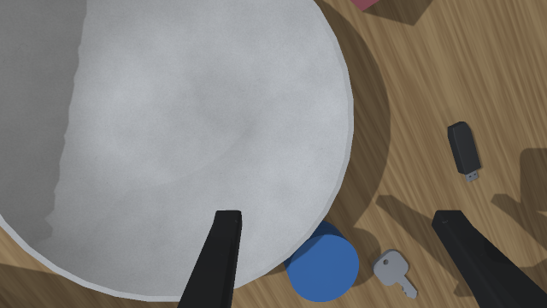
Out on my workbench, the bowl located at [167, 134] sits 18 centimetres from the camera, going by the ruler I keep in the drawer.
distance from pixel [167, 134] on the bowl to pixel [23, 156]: 7 centimetres
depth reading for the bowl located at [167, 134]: 18 centimetres
